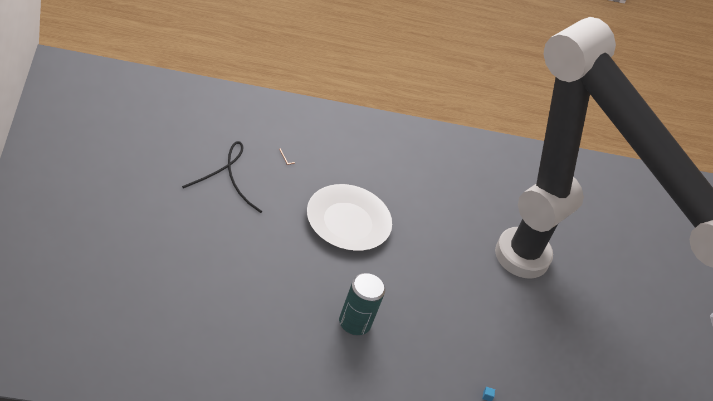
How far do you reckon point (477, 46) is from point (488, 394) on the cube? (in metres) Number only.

2.3

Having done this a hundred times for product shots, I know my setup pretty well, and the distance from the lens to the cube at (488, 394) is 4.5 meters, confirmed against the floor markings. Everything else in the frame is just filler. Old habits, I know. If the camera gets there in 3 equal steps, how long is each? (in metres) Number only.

1.5

